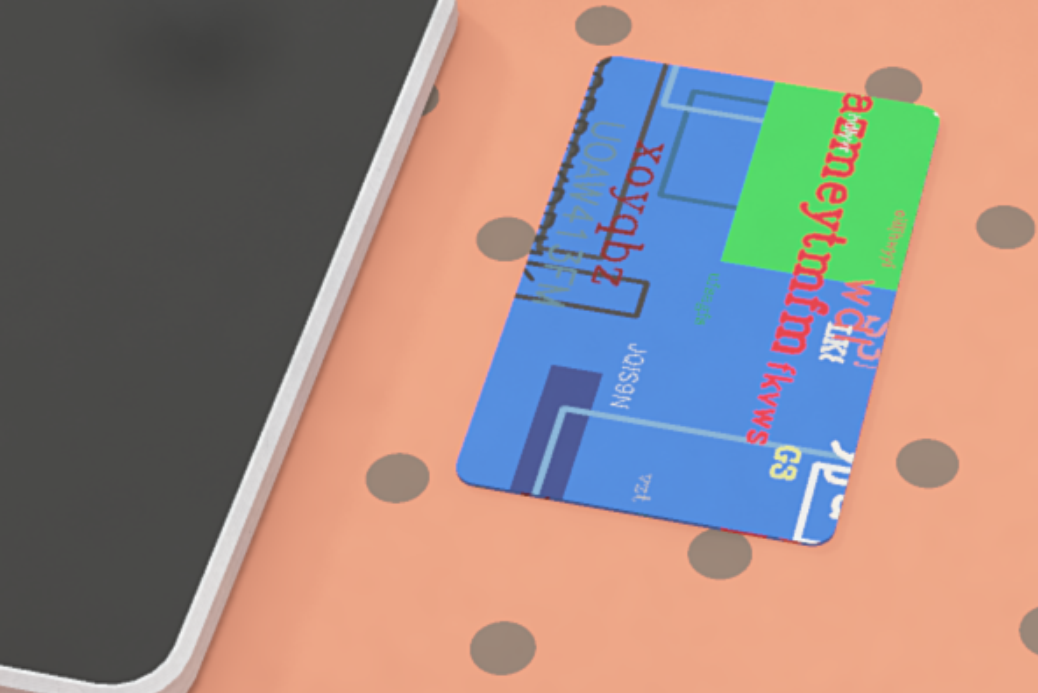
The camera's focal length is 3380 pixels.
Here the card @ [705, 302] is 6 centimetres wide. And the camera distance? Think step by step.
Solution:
True size ~ 6.0 cm, as given
Edges: (530, 252), (882, 343)
Apparent size = sqrt((882 - 530)**2 + (343 - 252)**2) = 364 px
Depth = focal length * true size / apparent size = 3380 * 6.0 / 364 = 55.7 cm
